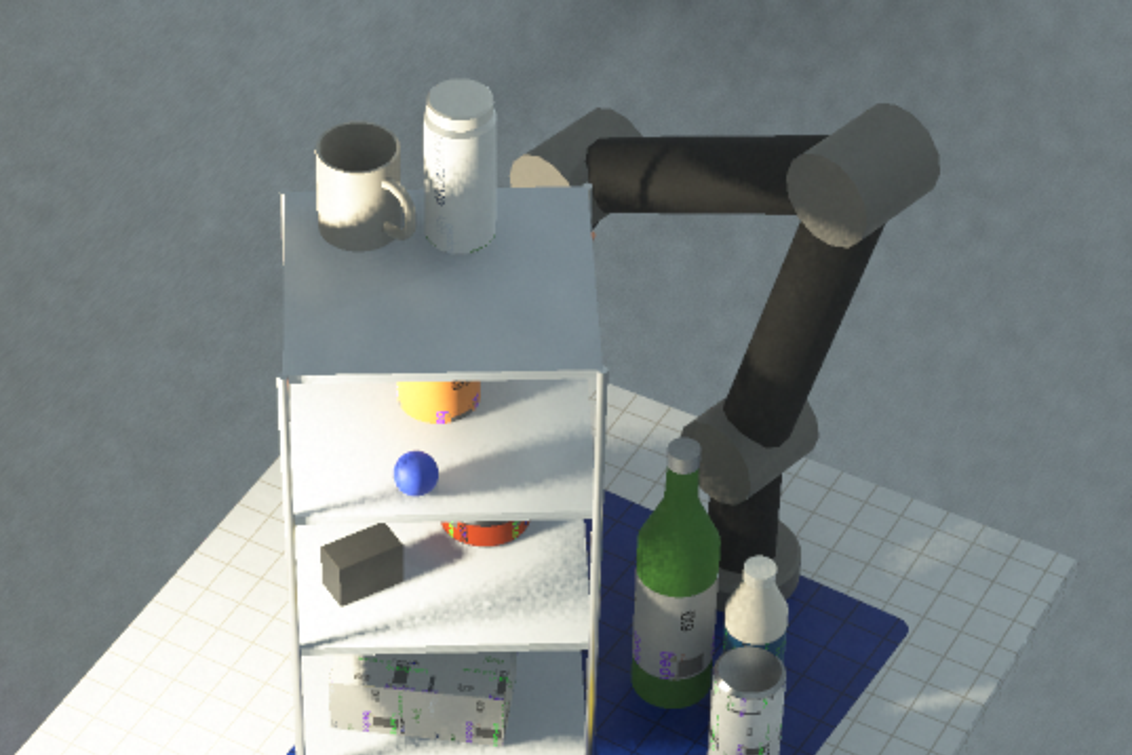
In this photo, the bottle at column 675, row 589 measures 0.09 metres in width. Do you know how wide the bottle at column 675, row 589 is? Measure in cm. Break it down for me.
Physical span ~ 9.0 cm (as stated)
So the width is 9.0 cm.
